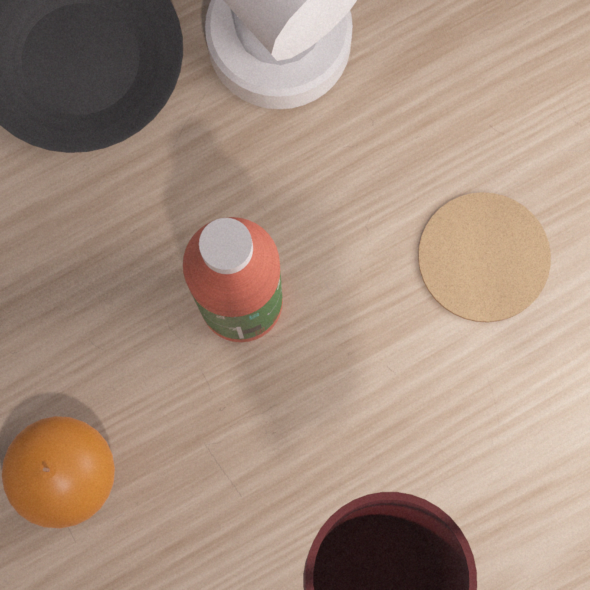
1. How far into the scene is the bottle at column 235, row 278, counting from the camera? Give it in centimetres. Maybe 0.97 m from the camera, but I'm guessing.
69.6
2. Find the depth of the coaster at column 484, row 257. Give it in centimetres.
85.6
